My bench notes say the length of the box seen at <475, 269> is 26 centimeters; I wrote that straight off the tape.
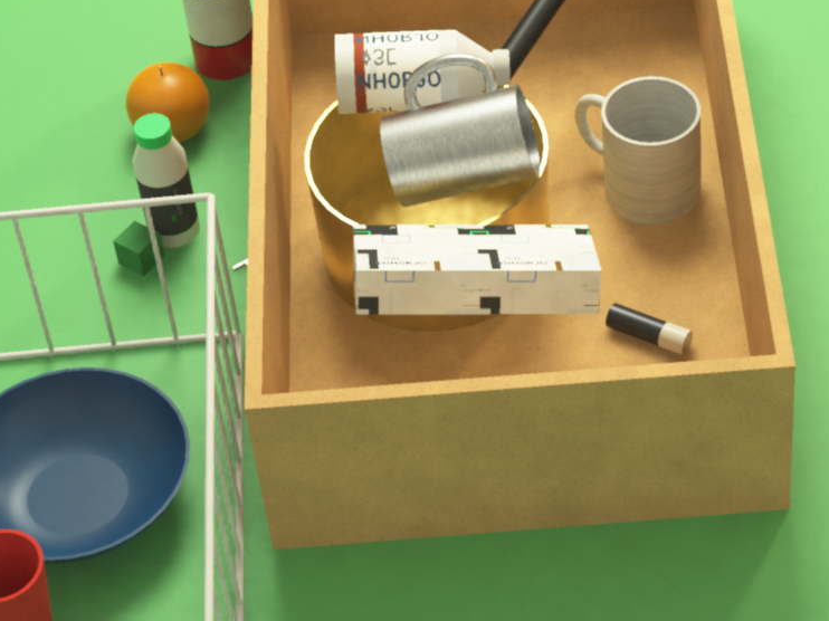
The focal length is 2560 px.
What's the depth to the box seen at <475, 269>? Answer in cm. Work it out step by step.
Physical span: about 26.0 cm (your figure)
Edge pixels: (353, 269), (600, 269)
Apparent span = 600 - 353 = 247 px
Depth = focal length * physical span / apparent span = 2560 * 26.0 / 247 = 269.5 cm
